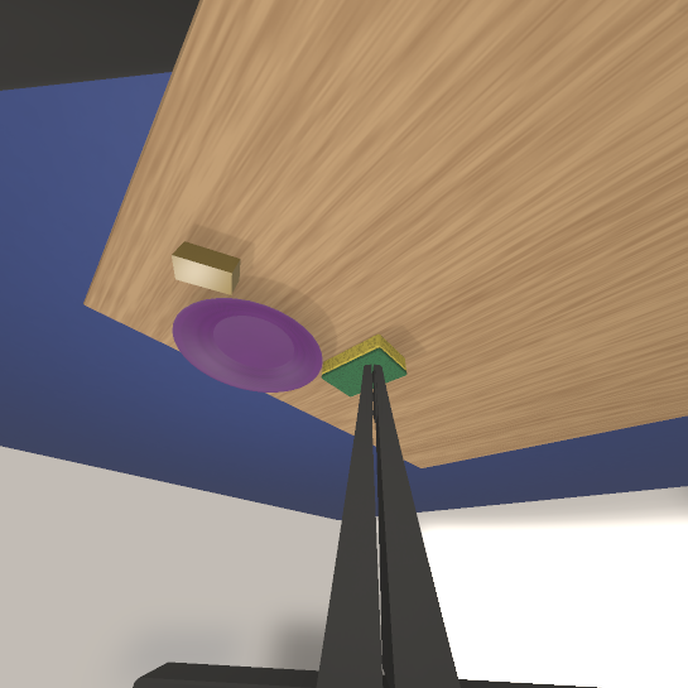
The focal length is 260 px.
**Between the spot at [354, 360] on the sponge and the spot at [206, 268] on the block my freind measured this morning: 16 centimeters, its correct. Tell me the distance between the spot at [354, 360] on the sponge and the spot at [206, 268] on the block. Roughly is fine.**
16 centimeters

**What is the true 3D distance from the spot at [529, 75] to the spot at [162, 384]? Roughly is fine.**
183 centimeters

